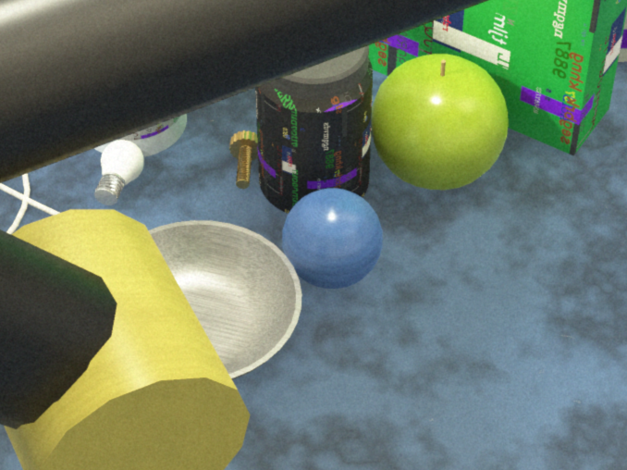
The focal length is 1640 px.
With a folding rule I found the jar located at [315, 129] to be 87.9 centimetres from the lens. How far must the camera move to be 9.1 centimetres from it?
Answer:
78.8 centimetres
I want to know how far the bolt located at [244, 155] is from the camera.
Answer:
~95.4 centimetres
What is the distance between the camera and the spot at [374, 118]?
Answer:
~92.9 centimetres
